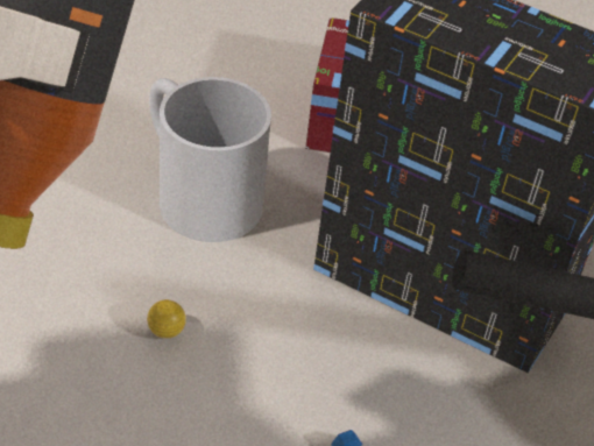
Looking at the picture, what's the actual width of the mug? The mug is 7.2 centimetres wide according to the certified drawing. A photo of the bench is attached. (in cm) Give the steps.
Real size = 7.2 cm (as stated)
Answer: 7.2 cm
